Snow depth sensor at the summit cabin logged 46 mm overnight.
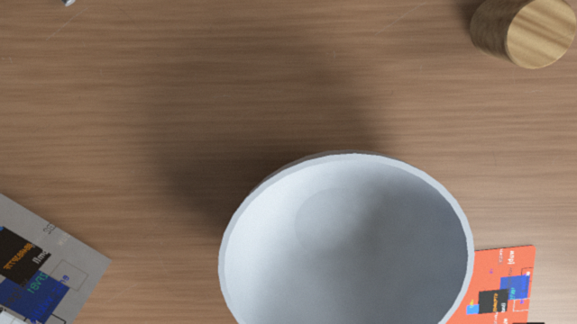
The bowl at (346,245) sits 256 mm from the camera.
